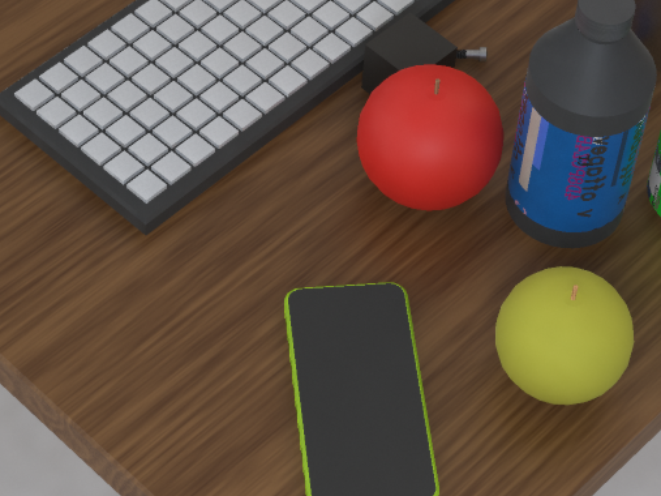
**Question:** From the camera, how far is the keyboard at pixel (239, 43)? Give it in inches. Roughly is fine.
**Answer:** 50 inches

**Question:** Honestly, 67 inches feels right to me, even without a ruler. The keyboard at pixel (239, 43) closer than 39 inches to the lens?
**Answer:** no

